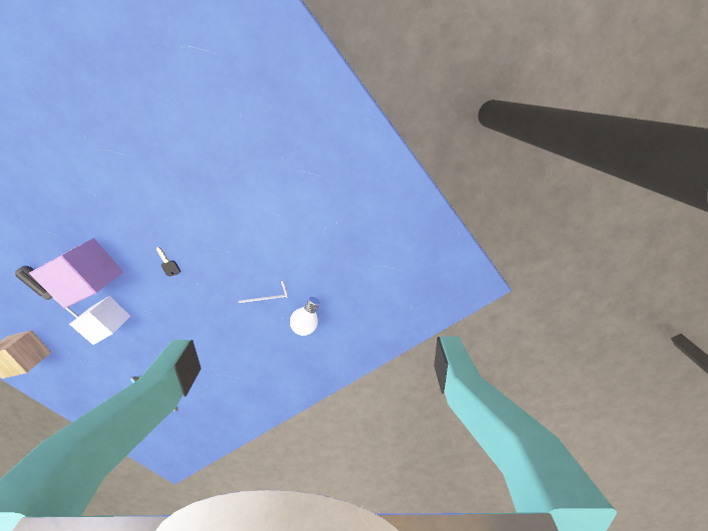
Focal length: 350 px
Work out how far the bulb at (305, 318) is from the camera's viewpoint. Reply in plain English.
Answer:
The distance between the lens and the bulb at (305, 318) is 18.9 inches.
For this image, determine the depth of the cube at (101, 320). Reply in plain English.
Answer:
The distance between the lens and the cube at (101, 320) is 19.2 inches.
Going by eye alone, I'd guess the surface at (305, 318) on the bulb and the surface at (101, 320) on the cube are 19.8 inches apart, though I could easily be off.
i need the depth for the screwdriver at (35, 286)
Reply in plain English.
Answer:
The distance from the camera to the screwdriver at (35, 286) is 19.3 inches.
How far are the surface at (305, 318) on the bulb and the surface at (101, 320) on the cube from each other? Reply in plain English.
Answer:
Between the surface at (305, 318) on the bulb and the surface at (101, 320) on the cube, the distance is 11.2 inches.
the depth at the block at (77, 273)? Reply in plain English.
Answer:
Measured from the camera, the block at (77, 273) is 17 inches away.
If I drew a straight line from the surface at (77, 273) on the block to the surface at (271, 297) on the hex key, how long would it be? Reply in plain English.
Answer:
As the crow flies, the surface at (77, 273) on the block to the surface at (271, 297) on the hex key is 9.3 inches.
